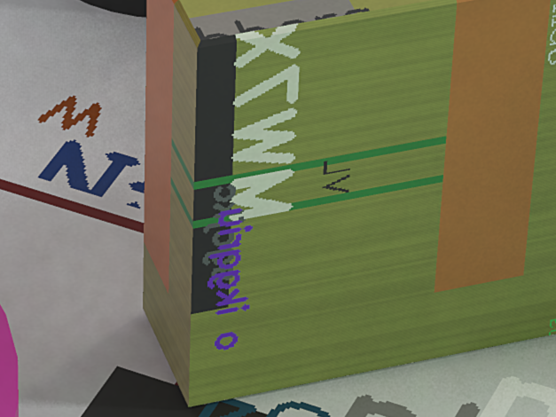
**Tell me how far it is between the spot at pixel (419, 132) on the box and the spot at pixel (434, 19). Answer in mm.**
About 22 millimetres.

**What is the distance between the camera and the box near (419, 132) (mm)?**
About 599 millimetres.

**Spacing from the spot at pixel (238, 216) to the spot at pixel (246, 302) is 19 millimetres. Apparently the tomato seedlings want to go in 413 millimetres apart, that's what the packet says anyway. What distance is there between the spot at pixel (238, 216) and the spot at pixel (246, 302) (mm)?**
19 millimetres.

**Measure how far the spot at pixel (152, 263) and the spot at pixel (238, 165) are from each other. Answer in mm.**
About 43 millimetres.

